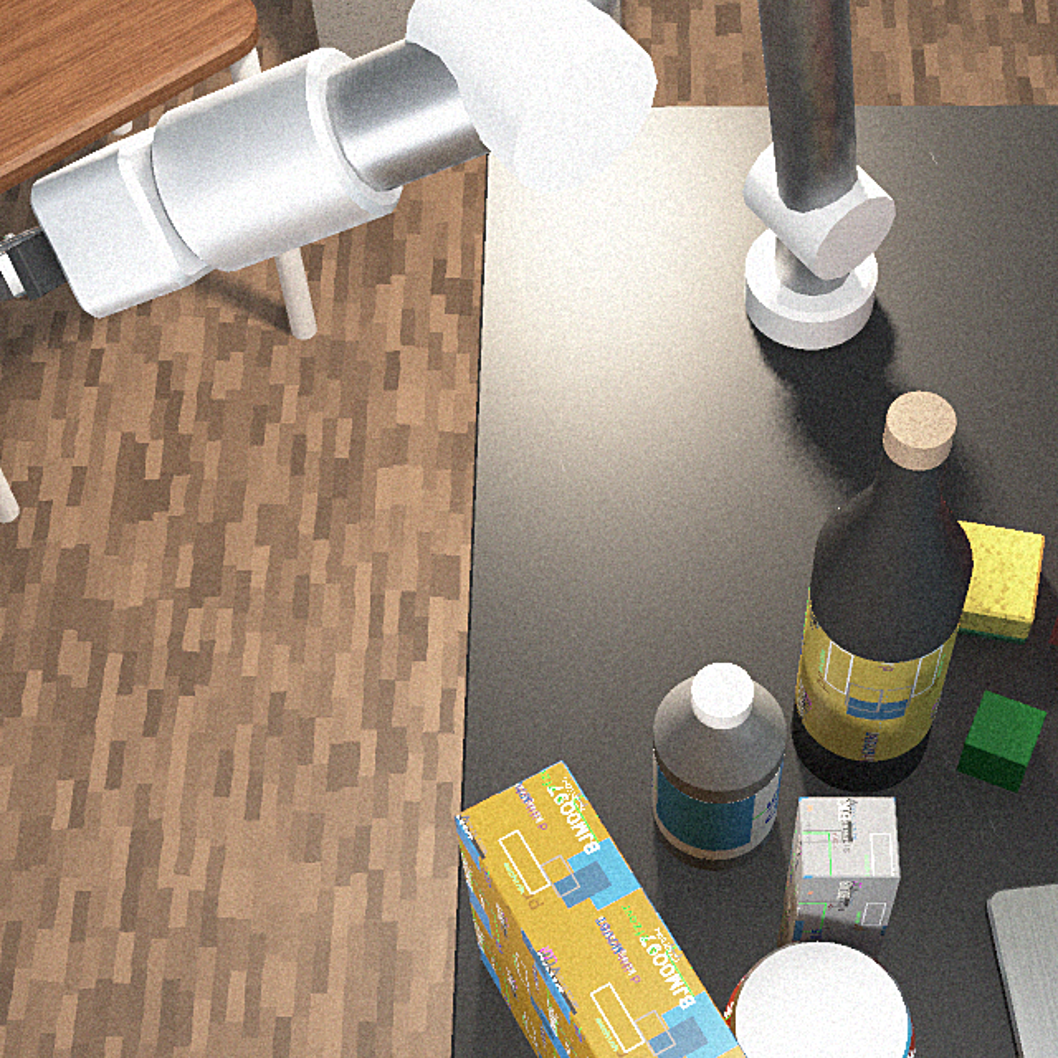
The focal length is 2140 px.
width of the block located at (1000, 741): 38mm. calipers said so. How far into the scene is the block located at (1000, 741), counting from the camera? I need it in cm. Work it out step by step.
Physical size ≈ 3.8 cm (as stated)
Edges: (971, 730), (1030, 752)
Apparent size = √((1030 - 971)² + (752 - 730)²) = 63 px
Depth = focal length · physical size / apparent size = 2140 · 3.8 / 63 = 129.1 cm
